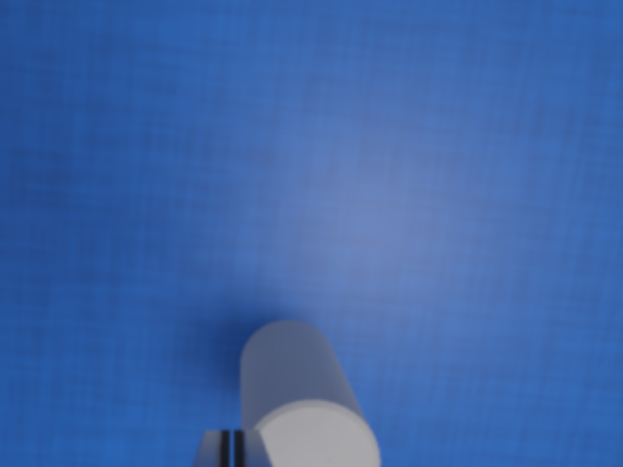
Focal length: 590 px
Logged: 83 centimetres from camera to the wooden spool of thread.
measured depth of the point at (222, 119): 22 centimetres
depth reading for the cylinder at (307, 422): 15.8 centimetres
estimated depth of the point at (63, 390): 22.6 centimetres
